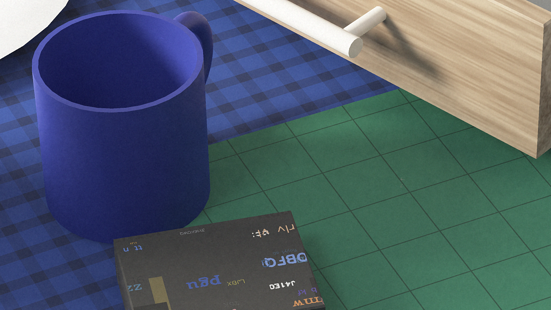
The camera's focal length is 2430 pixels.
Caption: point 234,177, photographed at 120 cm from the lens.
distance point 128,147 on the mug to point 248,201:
8.5 cm.
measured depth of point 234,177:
120 cm.
